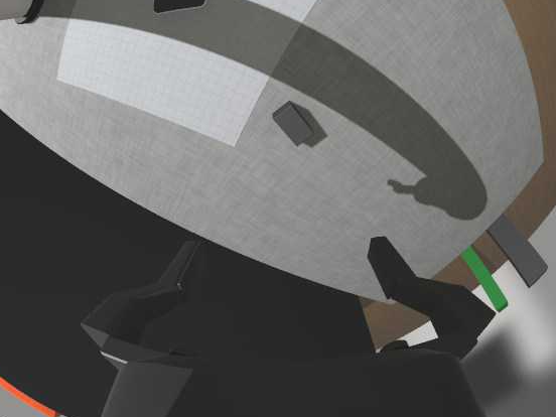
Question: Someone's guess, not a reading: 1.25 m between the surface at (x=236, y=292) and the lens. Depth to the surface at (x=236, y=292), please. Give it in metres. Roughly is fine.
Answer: 0.54 m

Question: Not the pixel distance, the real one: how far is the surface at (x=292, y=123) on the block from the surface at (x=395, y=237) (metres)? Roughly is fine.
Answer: 0.36 m

